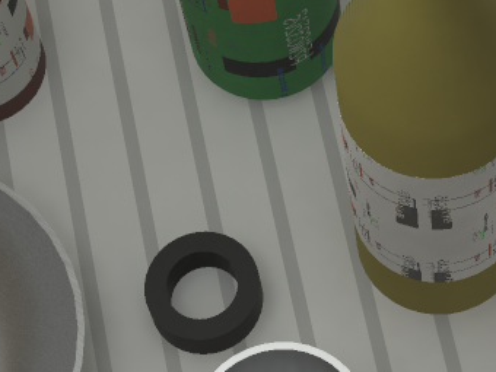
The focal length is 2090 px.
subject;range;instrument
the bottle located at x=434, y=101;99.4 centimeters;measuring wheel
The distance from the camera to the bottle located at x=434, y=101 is 99.4 centimeters.
